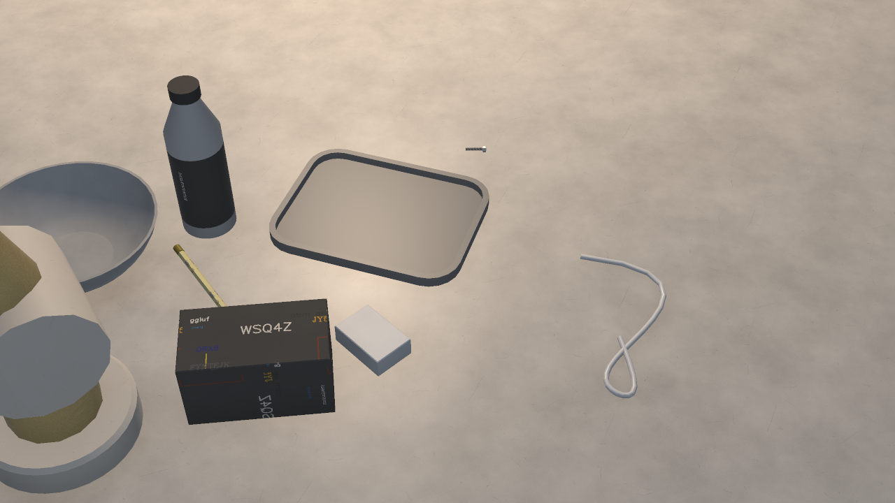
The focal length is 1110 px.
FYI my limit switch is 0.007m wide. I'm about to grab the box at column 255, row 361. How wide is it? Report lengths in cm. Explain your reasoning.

Distance ≈ 94.1 cm
Edge pixels: (176, 368), (331, 355)
Span in pixels = sqrt((331 - 176)^2 + (368 - 355)^2) = 156 px
Physical span = distance * span in pixels / focal length = 94.1 * 156 / 1110 = 13.2 cm
